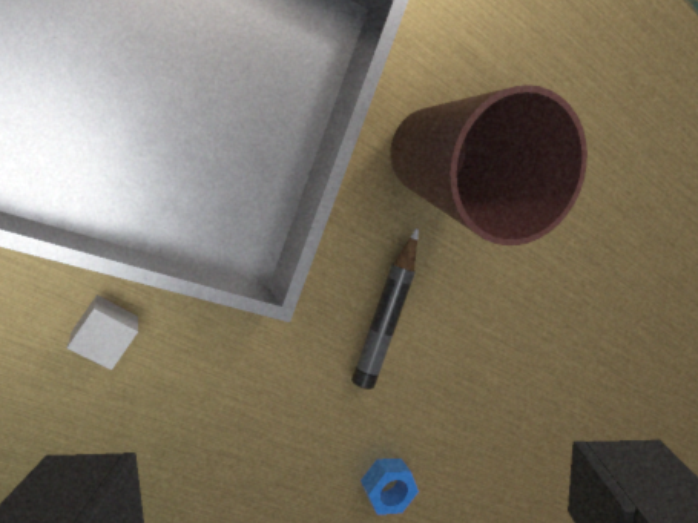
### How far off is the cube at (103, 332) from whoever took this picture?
Roughly 0.31 meters from the viewpoint.

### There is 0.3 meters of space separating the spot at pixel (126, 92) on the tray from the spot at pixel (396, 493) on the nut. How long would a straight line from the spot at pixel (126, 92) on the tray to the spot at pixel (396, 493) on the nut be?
It comes to 0.3 meters.

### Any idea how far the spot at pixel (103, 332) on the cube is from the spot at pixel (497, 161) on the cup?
It comes to 0.23 meters.

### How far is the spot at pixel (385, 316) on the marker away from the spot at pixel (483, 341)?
0.09 meters

